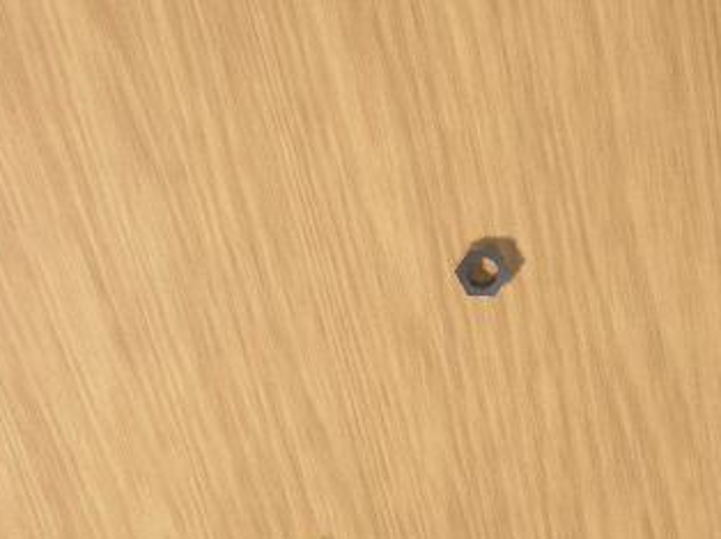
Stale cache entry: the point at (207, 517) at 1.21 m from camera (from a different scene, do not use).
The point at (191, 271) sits 0.262 m from the camera.
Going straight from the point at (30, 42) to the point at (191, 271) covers 0.071 m.
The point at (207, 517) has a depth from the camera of 0.281 m.
